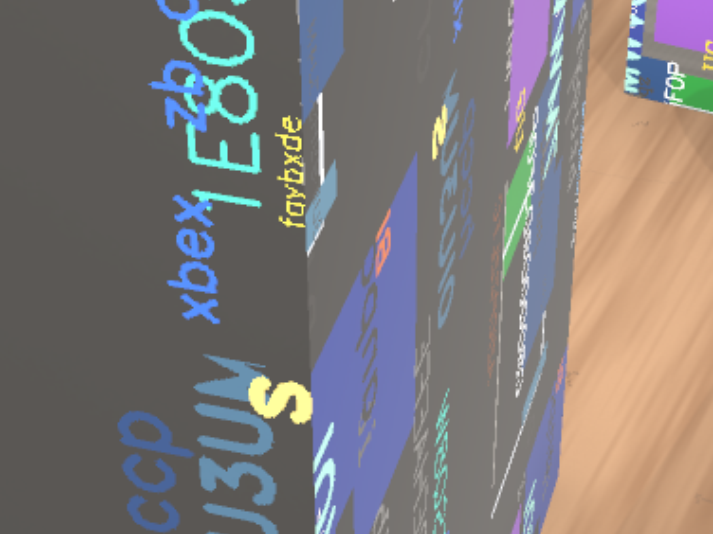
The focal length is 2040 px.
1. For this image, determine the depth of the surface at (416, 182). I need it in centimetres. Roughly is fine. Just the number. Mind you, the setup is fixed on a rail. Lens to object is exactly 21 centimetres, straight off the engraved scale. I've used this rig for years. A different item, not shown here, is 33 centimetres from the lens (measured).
21
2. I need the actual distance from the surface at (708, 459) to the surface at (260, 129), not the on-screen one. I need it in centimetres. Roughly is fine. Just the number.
23
